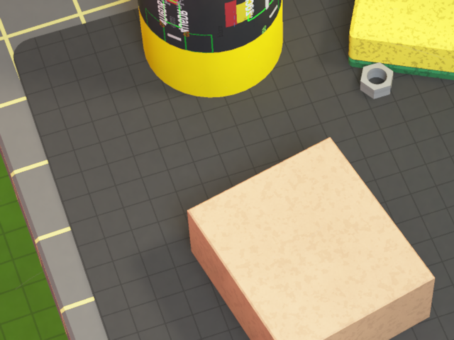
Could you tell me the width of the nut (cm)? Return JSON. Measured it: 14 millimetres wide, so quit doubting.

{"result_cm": 1.4}

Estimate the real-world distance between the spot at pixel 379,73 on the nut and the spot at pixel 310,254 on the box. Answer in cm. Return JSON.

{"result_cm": 12.4}

